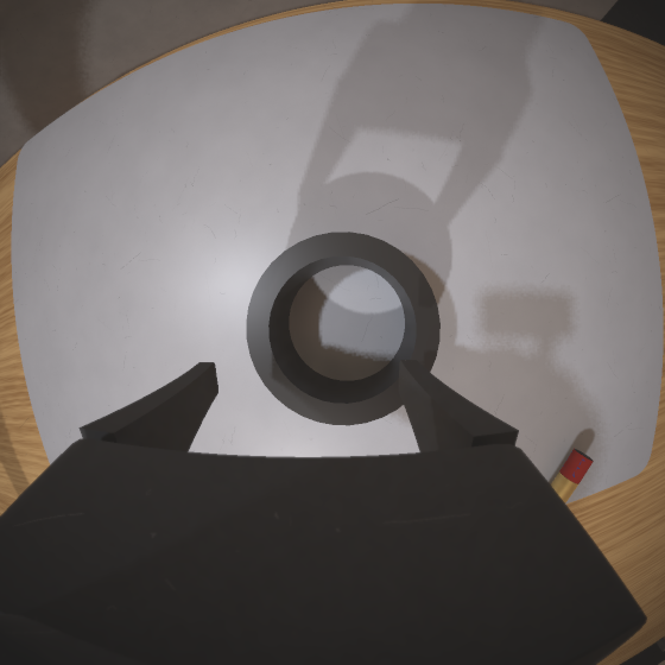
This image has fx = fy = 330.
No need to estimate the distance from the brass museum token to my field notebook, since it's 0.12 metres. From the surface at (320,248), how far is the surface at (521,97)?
Approximately 0.208 metres.
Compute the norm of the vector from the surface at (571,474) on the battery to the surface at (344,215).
Approximately 0.256 metres.
